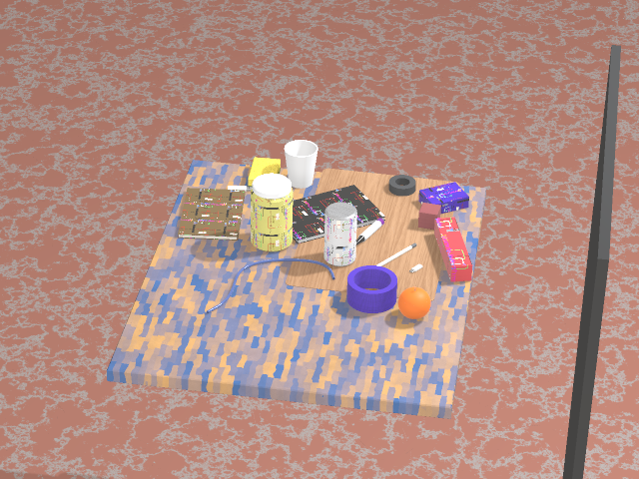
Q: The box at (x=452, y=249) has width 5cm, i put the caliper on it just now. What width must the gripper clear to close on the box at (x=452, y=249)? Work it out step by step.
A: Real span = 5.0 cm (as stated)
So the width is 5.0 cm.
